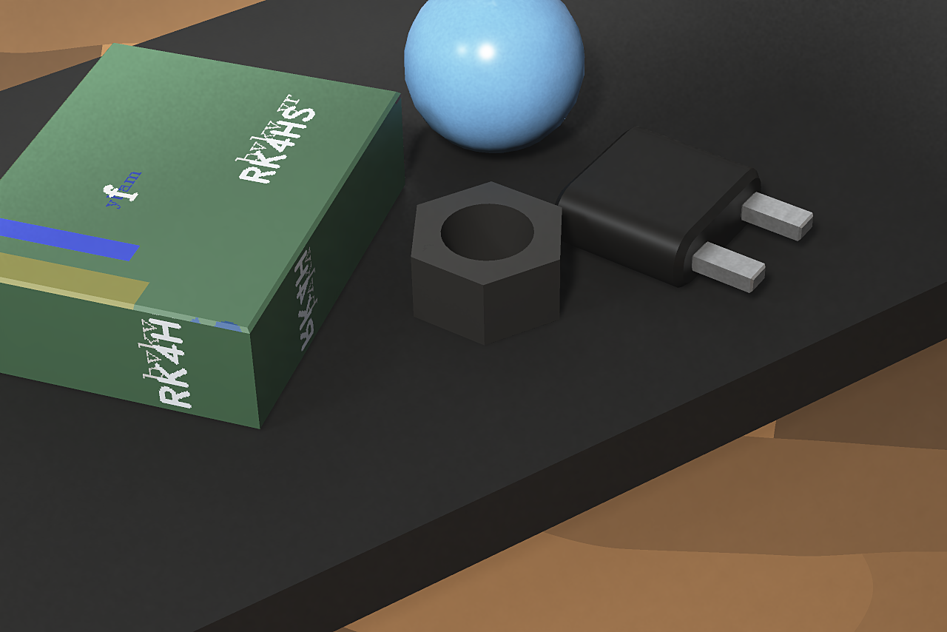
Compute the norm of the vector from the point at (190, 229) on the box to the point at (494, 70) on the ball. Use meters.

0.083 m

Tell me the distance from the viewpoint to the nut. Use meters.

0.478 m

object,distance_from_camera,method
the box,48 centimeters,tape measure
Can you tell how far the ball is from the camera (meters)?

0.517 m

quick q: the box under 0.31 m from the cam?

Nope

